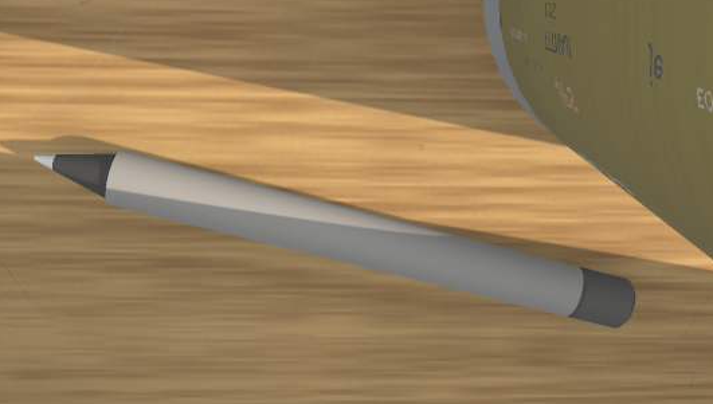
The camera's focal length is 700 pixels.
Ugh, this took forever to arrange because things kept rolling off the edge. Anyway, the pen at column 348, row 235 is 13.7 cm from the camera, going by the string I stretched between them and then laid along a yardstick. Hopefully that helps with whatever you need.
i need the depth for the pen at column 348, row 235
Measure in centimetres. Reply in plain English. Depth: 13.7 cm.
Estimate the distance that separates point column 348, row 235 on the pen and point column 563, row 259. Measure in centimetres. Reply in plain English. Straight line: 4.9 cm.
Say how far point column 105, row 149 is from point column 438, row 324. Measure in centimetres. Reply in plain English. 7.9 cm
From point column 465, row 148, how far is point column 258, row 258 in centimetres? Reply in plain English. 4.9 cm
